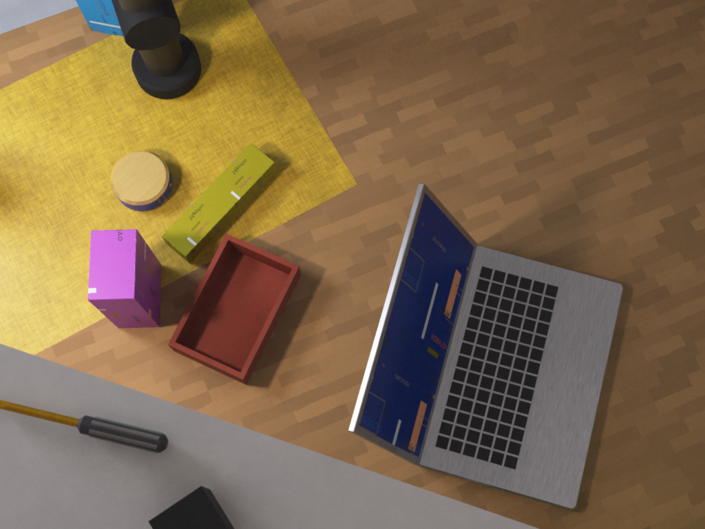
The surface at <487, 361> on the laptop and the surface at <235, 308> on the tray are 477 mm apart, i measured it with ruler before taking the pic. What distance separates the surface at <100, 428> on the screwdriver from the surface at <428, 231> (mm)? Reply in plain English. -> 872 mm
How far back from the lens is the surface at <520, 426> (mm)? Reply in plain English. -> The camera is 1750 mm from the surface at <520, 426>.
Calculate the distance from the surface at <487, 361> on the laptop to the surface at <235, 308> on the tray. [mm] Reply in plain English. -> That's given as 477 mm.
